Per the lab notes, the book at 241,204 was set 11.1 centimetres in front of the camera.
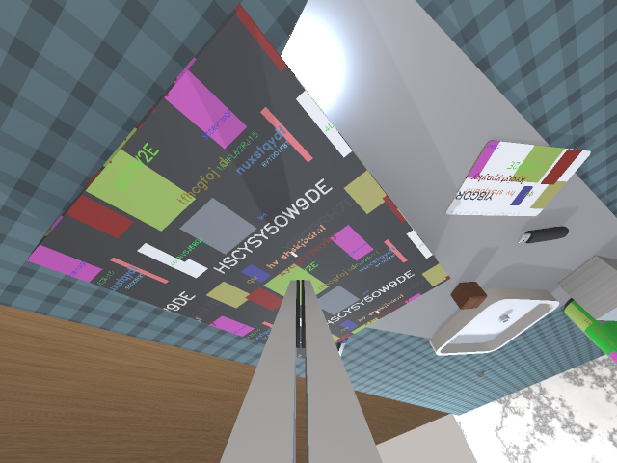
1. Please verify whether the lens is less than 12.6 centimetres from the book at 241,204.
Yes.
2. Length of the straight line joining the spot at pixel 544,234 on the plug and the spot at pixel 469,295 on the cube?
6.4 centimetres.
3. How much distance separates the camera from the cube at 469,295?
21.2 centimetres.
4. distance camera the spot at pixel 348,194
11.8 centimetres.
